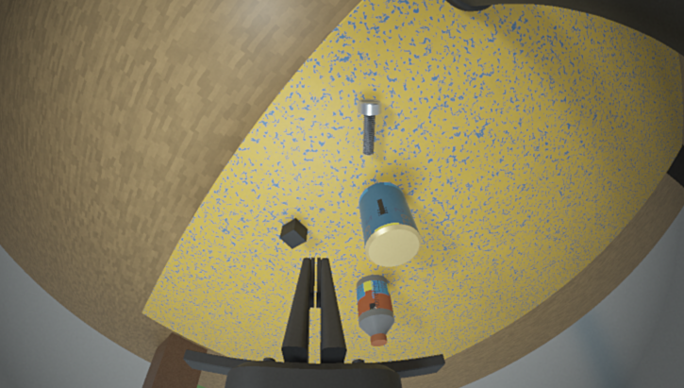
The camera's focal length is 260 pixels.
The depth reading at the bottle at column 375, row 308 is 45cm.
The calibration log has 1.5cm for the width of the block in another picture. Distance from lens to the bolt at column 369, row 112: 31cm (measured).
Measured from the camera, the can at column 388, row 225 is 31cm away.
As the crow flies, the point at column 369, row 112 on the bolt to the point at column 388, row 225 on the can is 14cm.
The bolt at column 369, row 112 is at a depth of 31cm.
